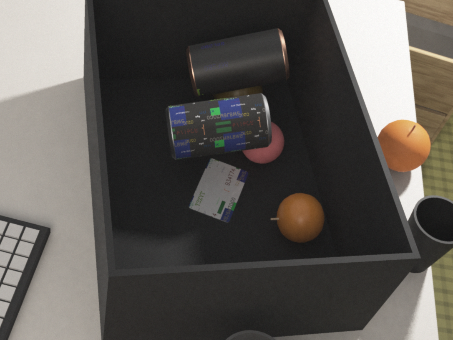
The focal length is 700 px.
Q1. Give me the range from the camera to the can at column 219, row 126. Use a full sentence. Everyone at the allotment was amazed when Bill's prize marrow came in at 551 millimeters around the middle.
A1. The depth at the can at column 219, row 126 is 825 millimeters.

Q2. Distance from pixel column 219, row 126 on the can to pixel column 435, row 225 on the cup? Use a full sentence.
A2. The 3D distance between pixel column 435, row 225 on the cup and pixel column 219, row 126 on the can comes to 293 millimeters.

